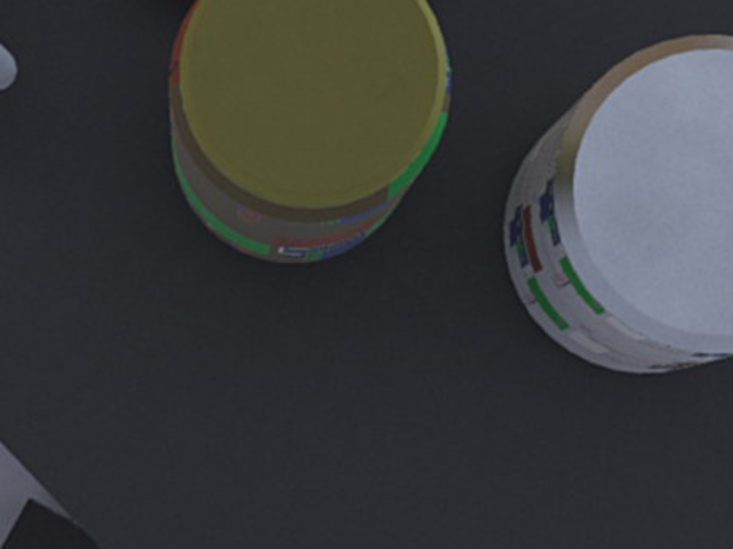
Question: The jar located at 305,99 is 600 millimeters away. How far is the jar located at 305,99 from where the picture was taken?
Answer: 600 millimeters

